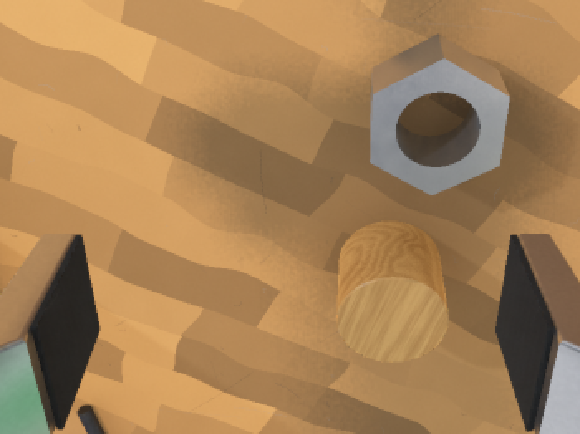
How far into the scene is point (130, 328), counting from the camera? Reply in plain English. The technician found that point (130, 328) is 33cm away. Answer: Point (130, 328) sits 33cm from the camera.
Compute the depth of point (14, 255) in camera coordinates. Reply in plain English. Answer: Point (14, 255) has a depth from the camera of 31.3cm.
